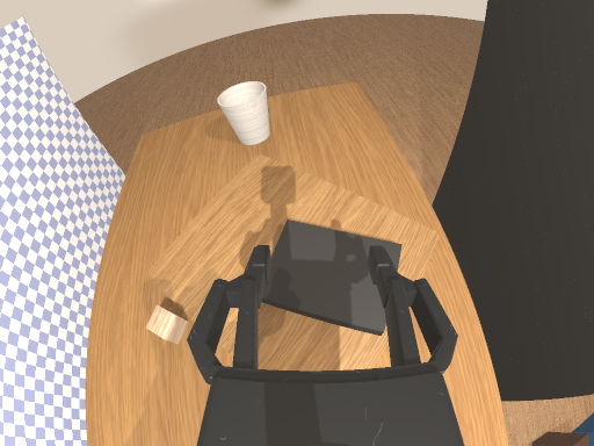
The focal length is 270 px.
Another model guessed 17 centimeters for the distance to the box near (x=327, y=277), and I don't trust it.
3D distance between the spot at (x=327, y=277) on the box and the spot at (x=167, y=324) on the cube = 19 centimeters
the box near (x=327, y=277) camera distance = 29 centimeters
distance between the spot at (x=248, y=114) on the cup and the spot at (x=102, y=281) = 36 centimeters
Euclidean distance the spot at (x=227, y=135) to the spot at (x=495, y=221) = 72 centimeters
